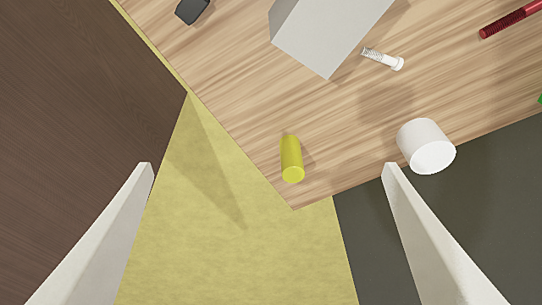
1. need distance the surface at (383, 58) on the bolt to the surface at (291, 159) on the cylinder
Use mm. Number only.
126
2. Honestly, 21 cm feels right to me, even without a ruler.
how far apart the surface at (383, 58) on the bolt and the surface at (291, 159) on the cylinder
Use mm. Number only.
126
